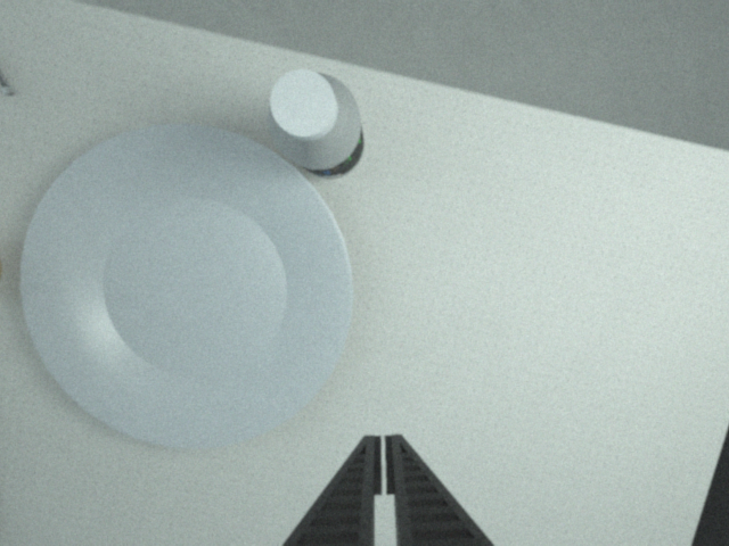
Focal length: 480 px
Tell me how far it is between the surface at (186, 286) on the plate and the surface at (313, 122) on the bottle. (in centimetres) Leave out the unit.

19.9

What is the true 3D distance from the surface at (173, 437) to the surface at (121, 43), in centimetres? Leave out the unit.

29.1

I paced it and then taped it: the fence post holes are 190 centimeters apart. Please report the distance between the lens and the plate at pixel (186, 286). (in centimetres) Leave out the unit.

36.9

